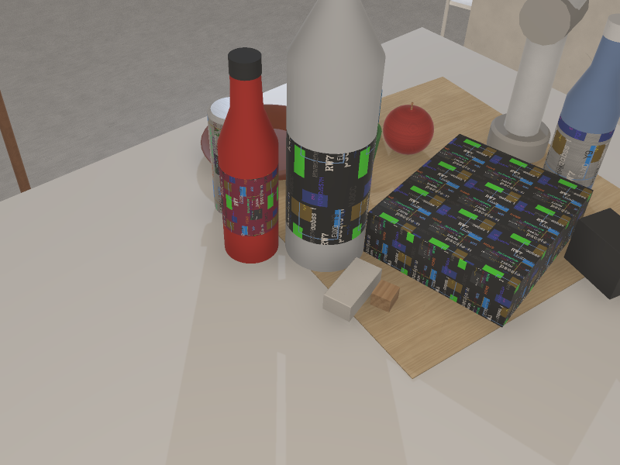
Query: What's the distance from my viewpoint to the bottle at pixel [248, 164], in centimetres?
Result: about 64.7 cm
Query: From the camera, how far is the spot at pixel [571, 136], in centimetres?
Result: about 74.8 cm
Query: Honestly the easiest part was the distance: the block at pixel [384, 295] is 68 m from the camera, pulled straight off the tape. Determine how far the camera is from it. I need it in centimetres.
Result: Roughly 68.2 cm. The 68 m figure must have the wrong number or unit.
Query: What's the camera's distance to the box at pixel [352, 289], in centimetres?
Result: about 67.9 cm
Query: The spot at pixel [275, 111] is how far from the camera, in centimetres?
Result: about 93.4 cm
